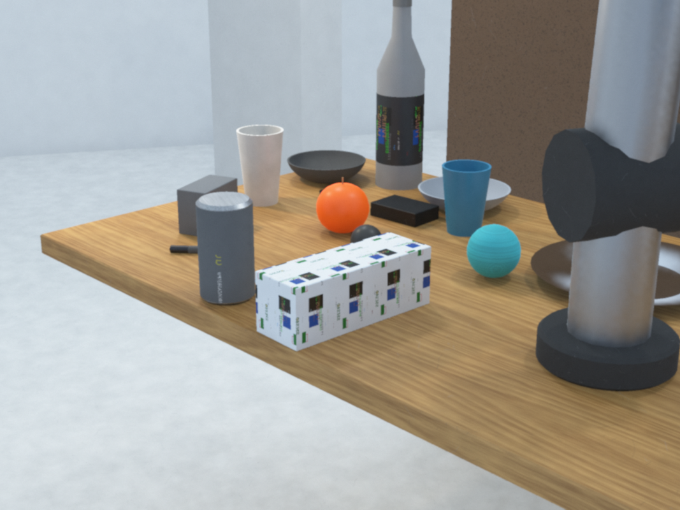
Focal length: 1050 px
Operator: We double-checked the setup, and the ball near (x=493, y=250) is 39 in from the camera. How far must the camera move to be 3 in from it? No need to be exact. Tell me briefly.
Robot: It works out to 36 in.
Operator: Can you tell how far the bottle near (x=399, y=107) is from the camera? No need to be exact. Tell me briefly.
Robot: That's 50 in.
